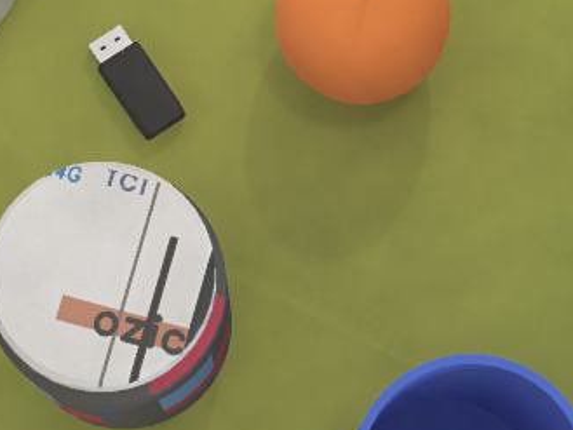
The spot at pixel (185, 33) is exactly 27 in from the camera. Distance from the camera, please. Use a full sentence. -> Relative to the camera, the spot at pixel (185, 33) sits at a depth of 27 in.
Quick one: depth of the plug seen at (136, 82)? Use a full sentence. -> The range from the camera to the plug seen at (136, 82) is 26.5 in.
